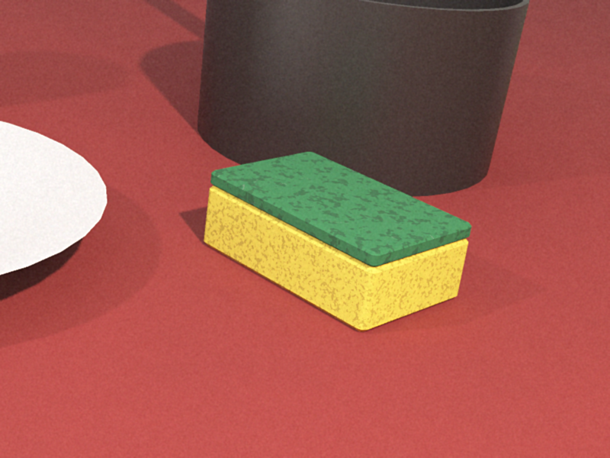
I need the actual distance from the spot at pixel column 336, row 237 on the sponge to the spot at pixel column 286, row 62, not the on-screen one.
about 148mm
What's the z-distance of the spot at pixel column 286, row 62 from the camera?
about 534mm
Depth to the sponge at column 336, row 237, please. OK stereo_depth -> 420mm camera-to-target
420mm
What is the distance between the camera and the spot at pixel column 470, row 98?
about 561mm
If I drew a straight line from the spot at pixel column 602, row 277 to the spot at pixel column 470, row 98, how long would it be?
about 116mm
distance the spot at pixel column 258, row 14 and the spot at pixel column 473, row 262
about 161mm
